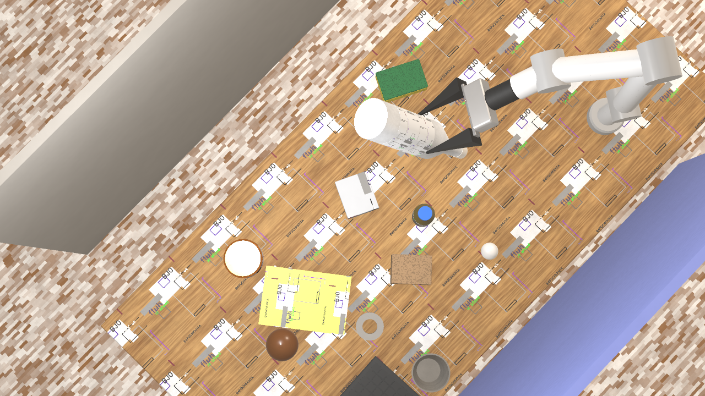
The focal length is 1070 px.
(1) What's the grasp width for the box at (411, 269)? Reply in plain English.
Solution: The box at (411, 269) measures 0.09m across.
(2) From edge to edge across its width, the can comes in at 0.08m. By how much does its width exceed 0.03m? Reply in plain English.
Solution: Going by the figure you gave, it's 0.05m.
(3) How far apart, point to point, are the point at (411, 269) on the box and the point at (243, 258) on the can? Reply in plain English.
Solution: The 3D distance between the point at (411, 269) on the box and the point at (243, 258) on the can comes to 0.34m.
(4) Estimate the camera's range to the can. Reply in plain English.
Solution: The depth of the can is 2.21m.
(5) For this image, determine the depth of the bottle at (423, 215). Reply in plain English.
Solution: The camera is separated from the bottle at (423, 215) by 2.15m.
